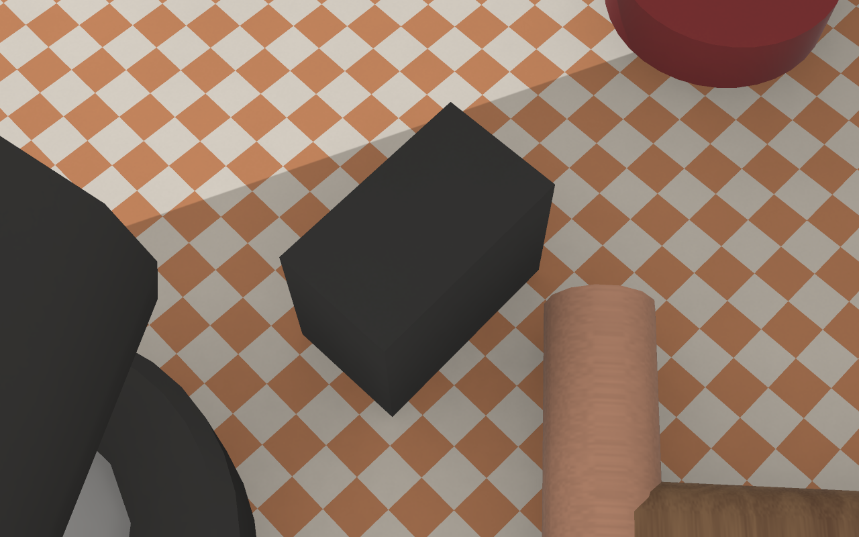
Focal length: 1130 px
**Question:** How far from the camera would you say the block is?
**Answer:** 24.3 centimeters

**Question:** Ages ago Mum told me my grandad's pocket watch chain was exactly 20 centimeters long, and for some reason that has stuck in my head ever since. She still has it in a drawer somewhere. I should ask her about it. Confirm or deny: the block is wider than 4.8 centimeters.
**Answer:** Yes

